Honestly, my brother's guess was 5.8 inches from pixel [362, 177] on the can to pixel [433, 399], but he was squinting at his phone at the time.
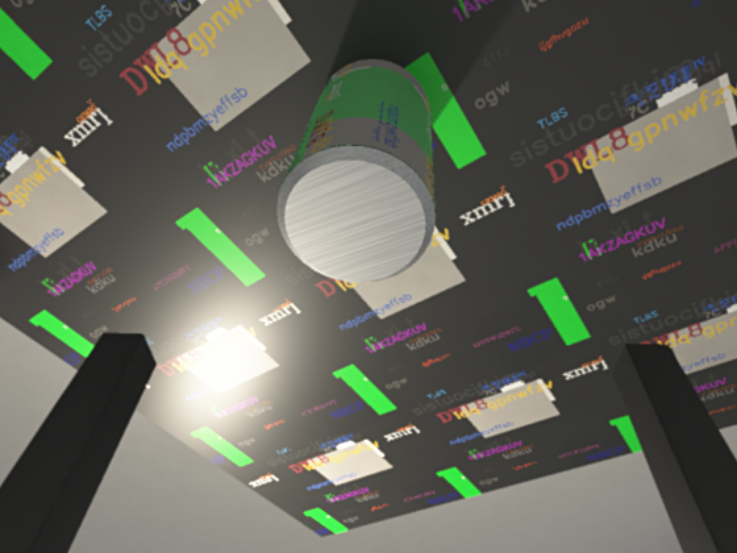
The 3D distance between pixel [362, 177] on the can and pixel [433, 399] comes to 12.3 inches.
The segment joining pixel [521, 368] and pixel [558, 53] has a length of 9.9 inches.
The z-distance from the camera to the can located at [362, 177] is 7.8 inches.
